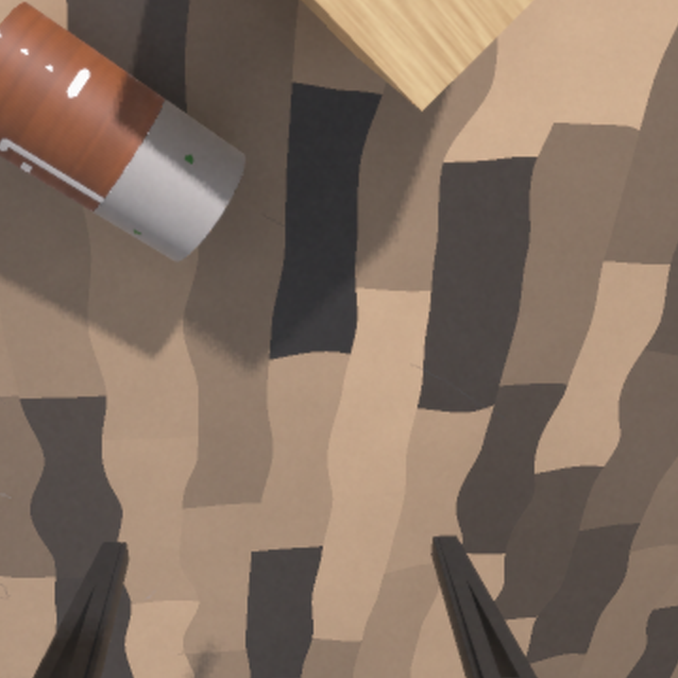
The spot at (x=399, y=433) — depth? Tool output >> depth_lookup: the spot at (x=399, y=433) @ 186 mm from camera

186 mm.

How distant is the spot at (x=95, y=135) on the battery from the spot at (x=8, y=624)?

168 mm.

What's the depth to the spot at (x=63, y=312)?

147 mm.

